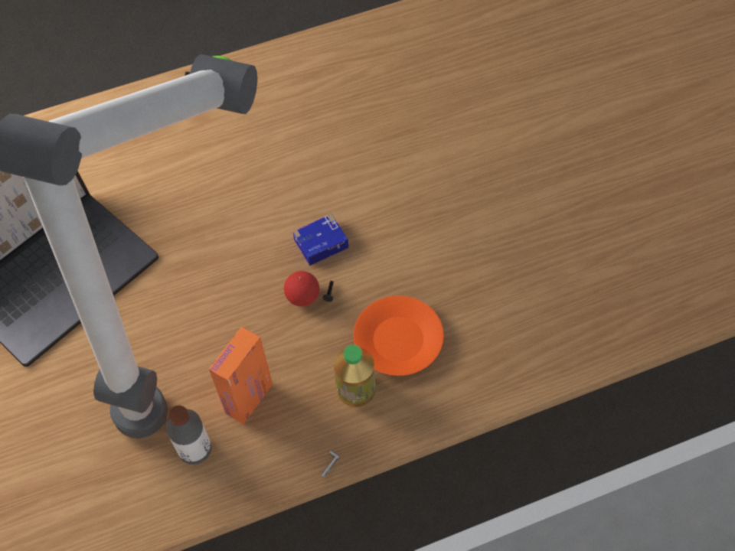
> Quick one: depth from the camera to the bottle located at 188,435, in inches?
63.3 inches
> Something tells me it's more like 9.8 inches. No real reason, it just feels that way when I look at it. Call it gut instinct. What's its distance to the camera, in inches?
63.3 inches
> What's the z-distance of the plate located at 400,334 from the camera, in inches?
71.3 inches
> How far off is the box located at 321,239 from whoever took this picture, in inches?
74.4 inches
